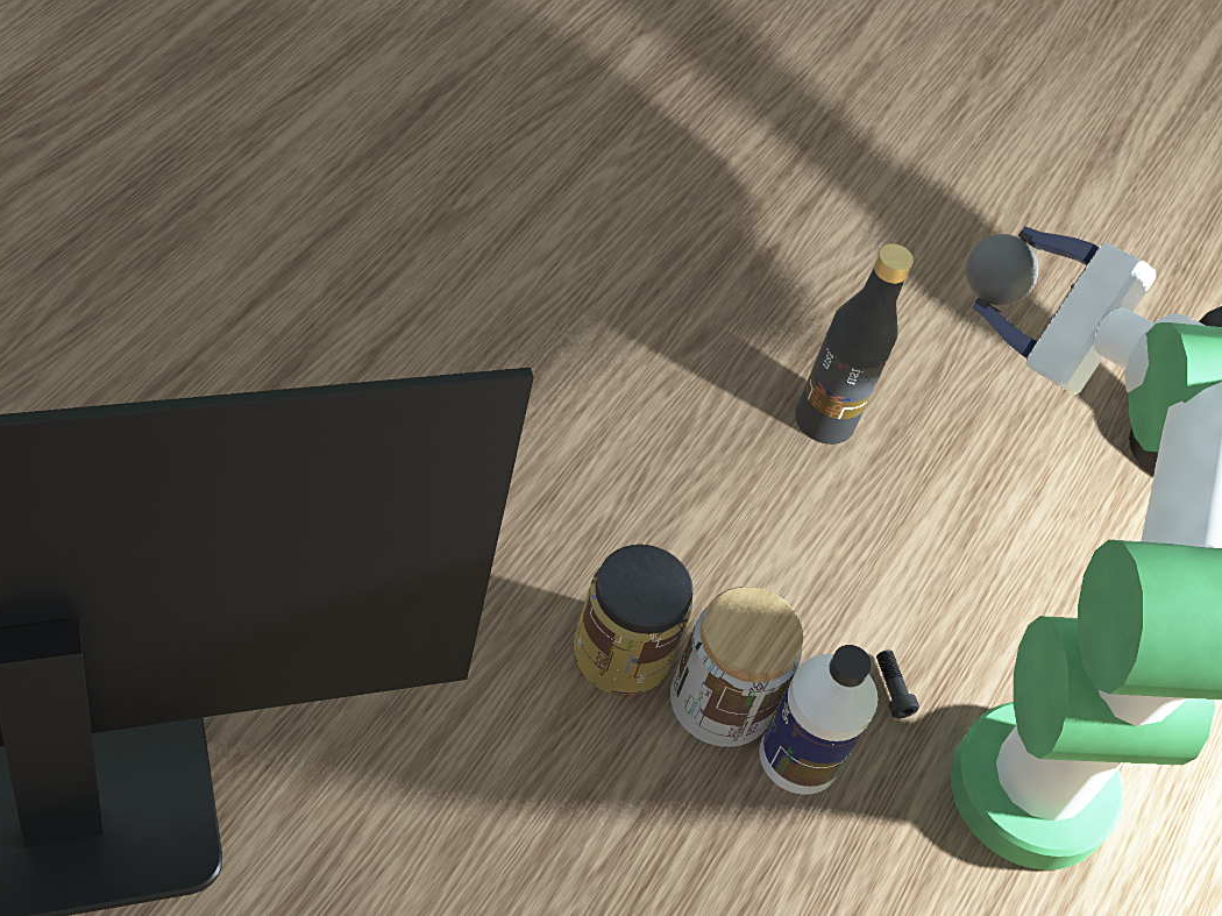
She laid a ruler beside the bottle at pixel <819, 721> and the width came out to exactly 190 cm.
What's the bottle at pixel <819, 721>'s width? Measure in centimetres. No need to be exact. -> It looks closer to 7 cm, so I'd double-check that 190 cm.
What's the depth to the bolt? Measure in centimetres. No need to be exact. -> 155 cm
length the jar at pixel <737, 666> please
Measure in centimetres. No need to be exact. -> 14 cm
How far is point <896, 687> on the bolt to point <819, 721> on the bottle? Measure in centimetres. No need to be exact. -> 16 cm
